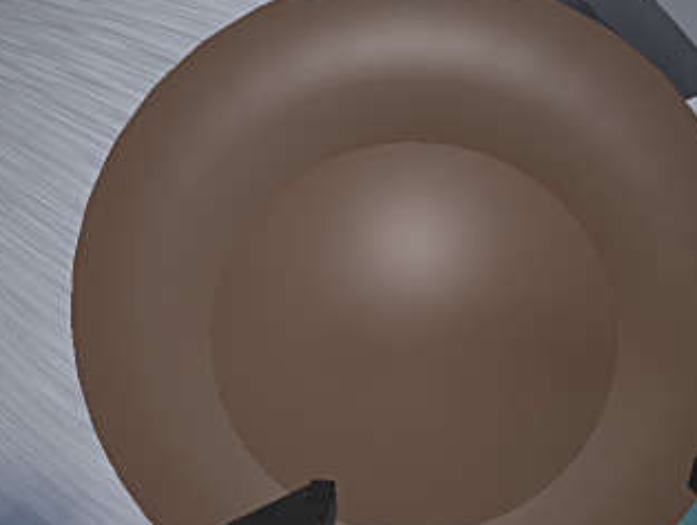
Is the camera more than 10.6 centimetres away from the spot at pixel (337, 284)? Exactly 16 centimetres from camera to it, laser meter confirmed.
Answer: Yes
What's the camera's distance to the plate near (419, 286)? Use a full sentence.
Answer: The distance from the camera to the plate near (419, 286) is 15.6 centimetres.
